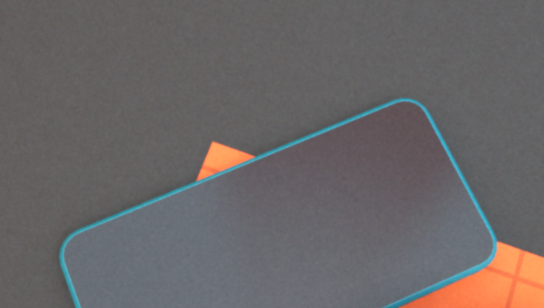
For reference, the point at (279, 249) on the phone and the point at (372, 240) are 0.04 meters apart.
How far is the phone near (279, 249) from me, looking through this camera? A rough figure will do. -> 0.35 meters
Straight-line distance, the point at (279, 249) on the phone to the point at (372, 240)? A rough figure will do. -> 0.04 meters
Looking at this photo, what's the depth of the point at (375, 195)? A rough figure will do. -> 0.36 meters
